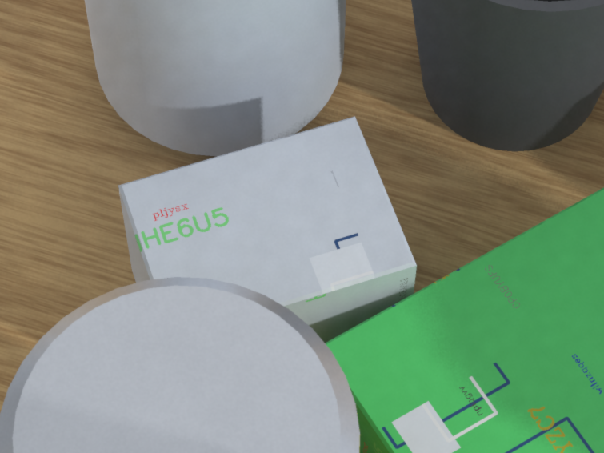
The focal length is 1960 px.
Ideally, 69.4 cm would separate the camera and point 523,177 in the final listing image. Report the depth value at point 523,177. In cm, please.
55 cm
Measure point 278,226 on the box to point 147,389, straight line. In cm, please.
9.7 cm
